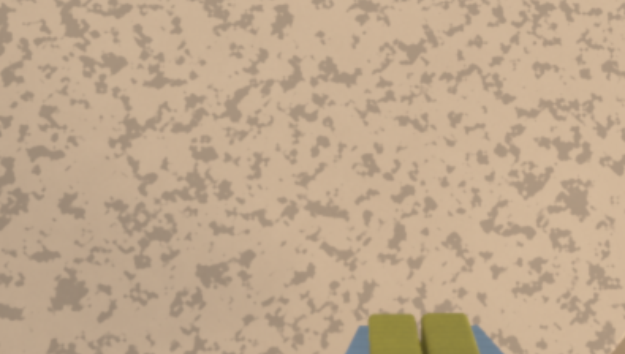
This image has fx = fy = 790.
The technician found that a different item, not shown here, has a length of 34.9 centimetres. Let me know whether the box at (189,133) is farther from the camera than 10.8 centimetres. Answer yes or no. yes
